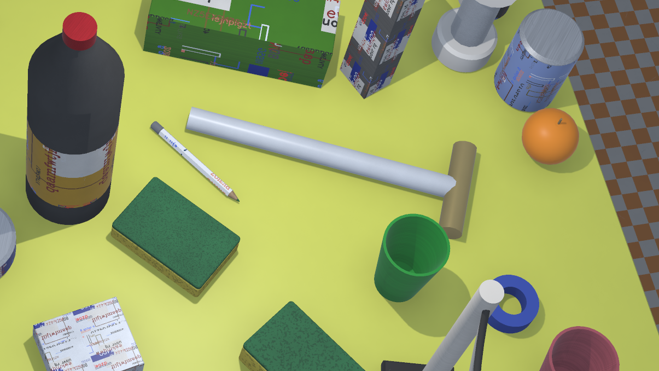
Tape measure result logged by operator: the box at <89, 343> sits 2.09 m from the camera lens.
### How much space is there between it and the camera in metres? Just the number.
2.09

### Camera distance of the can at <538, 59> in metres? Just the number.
2.31

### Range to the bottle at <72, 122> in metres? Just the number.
1.94

